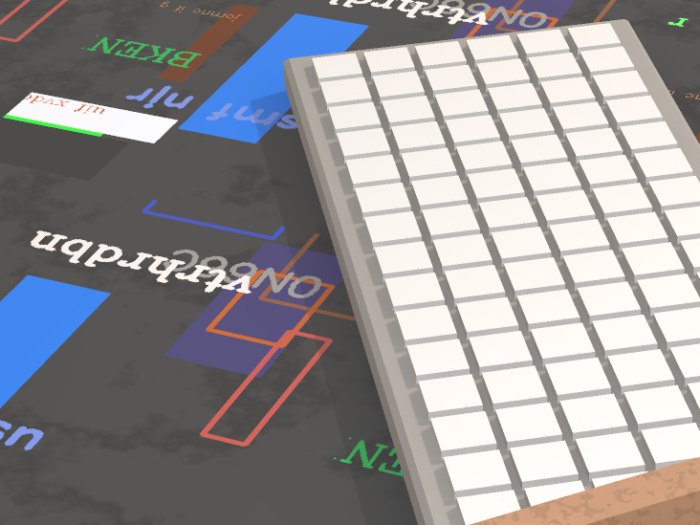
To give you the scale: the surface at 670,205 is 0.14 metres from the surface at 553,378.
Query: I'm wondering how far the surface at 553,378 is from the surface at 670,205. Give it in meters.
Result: 0.14 metres.
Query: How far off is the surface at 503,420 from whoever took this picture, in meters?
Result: 0.961 metres.
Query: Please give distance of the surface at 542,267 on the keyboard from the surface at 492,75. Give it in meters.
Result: 0.172 metres.
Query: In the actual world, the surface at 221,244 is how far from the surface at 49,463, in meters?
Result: 0.17 metres.
